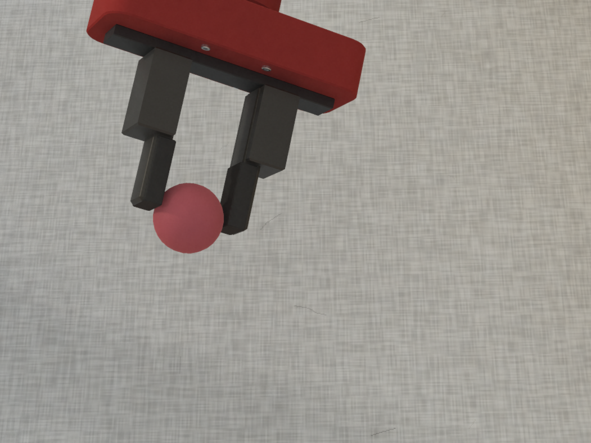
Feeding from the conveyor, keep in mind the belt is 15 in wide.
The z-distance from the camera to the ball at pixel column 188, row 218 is 28.6 in.
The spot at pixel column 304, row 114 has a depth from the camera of 39.6 in.
